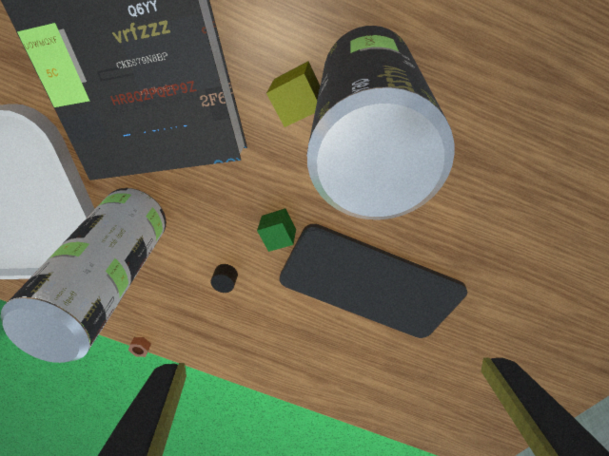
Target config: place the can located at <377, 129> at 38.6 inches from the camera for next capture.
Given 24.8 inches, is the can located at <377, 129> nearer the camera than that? Yes
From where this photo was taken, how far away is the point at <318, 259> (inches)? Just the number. 13.5
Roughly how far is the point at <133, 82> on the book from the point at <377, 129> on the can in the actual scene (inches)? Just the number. 7.2
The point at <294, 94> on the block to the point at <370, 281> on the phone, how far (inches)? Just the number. 6.8
